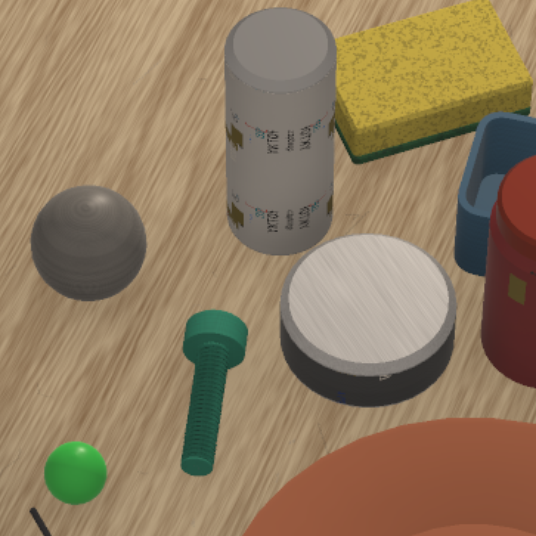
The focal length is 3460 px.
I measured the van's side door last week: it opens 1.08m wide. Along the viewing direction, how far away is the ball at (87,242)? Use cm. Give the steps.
Actual size ≈ 5.5 cm
Edge pixels: (31, 242), (145, 242)
Apparent size = 145 - 31 = 114 px
Depth = focal length · actual size / apparent size = 3460 · 5.5 / 114 = 166.9 cm
